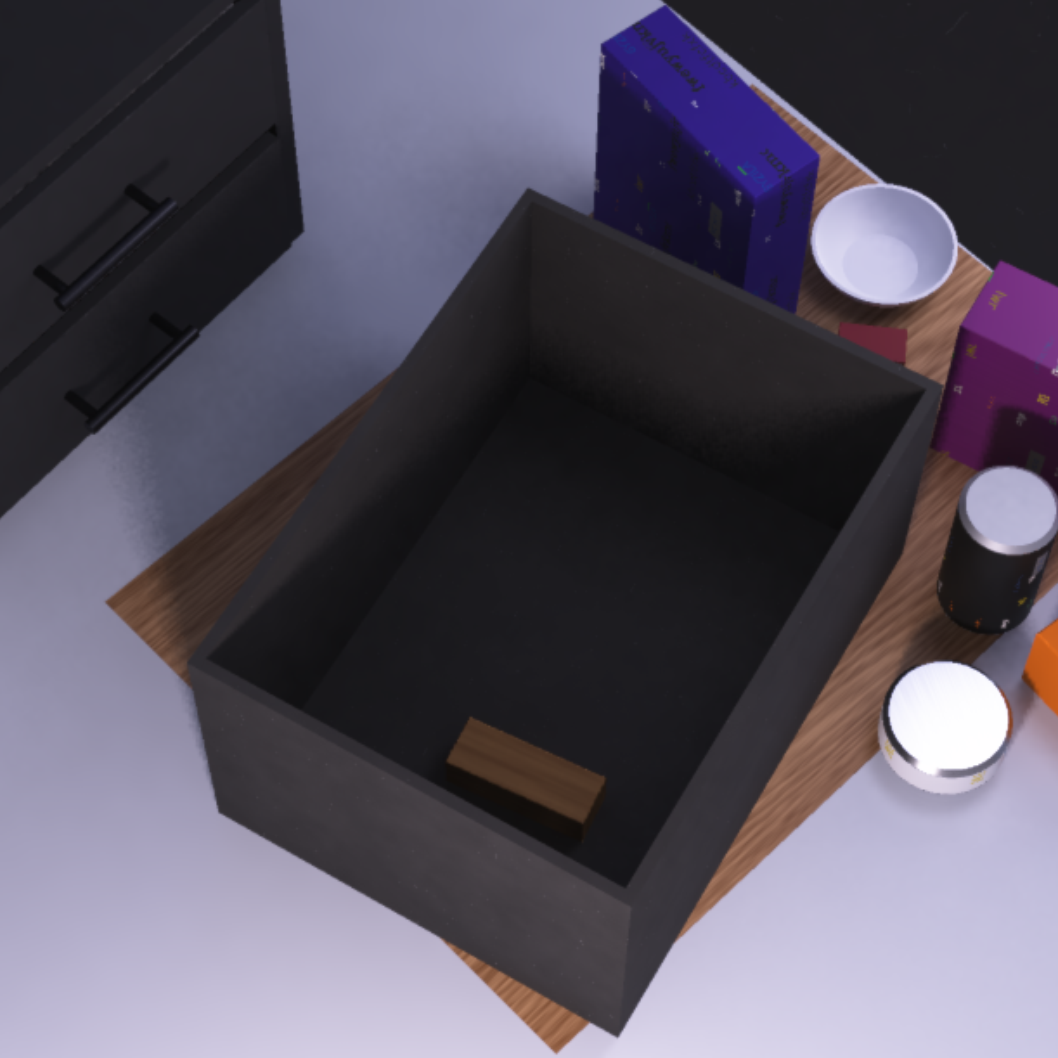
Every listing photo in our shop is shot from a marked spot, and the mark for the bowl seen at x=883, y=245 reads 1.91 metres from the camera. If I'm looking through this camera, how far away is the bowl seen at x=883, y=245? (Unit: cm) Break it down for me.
Distance from the camera ~ 191.0 cm (from the question)
No estimate is needed, so the answer is 191.0 cm.
